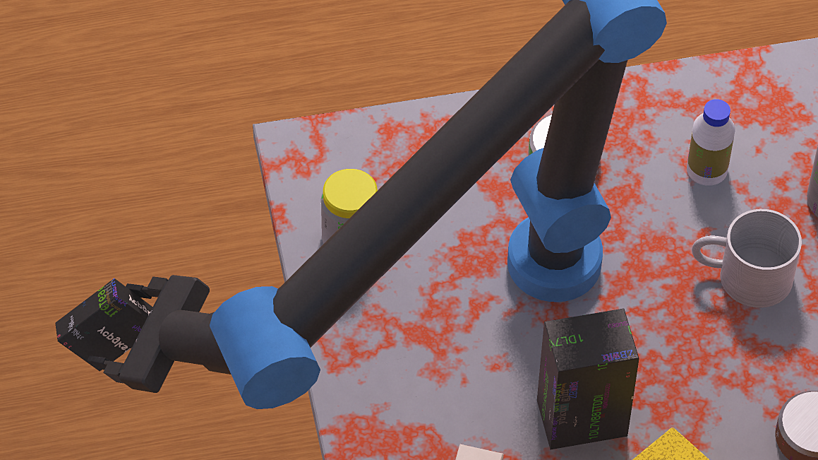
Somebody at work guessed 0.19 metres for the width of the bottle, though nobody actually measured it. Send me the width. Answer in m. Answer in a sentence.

The width across the bottle works out to 0.05 metres.

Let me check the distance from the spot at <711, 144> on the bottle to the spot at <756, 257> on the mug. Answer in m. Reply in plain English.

Straight-line distance, the spot at <711, 144> on the bottle to the spot at <756, 257> on the mug: 0.14 metres.

